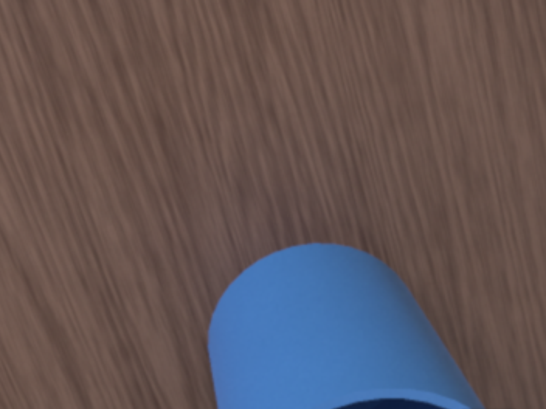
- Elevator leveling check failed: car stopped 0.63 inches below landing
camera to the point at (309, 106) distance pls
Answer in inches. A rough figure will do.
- 12 inches.
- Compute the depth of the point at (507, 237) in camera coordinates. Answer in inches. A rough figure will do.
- 13 inches.
